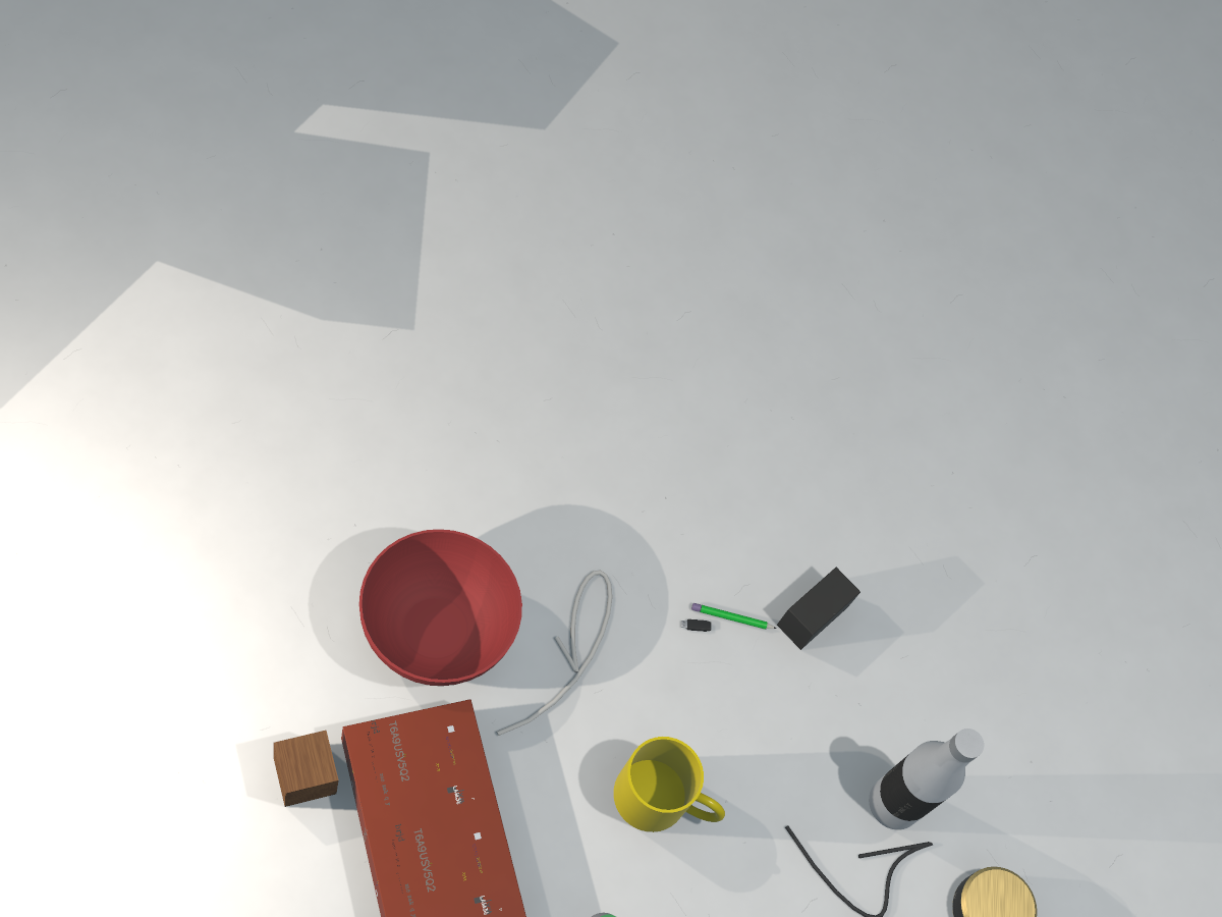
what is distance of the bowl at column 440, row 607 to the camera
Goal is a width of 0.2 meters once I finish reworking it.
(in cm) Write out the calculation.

Physical span ≈ 17.2 cm
Edges: (383, 550), (496, 663)
Span in pixels = sqrt((496 - 383)^2 + (663 - 550)^2) = 160 px
Focal length ≈ 1770 px
Depth = focal length * physical span / span in pixels = 1770 * 17.2 / 160 = 190.3 cm
